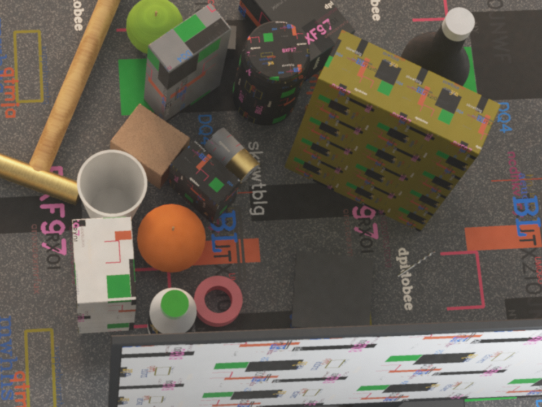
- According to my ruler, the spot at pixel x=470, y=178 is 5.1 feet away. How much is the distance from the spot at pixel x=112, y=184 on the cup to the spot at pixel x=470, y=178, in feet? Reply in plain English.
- Taking depth into account, the spot at pixel x=112, y=184 on the cup and the spot at pixel x=470, y=178 are 1.2 feet apart.
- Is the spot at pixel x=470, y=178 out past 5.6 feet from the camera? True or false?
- False
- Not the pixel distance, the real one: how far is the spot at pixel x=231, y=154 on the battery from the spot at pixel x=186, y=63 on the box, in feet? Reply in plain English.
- The distance from the spot at pixel x=231, y=154 on the battery to the spot at pixel x=186, y=63 on the box is 0.4 feet.
